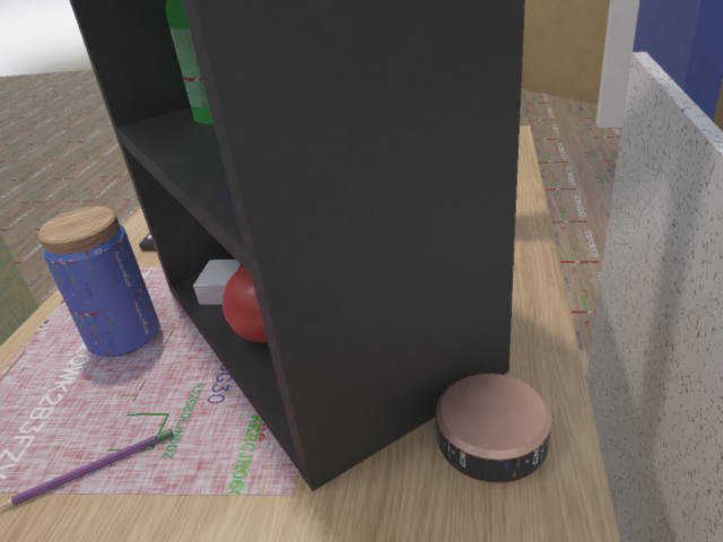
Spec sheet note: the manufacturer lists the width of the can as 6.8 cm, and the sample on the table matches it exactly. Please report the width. 6.8 cm
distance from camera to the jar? 45.8 cm
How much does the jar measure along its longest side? 12.6 cm
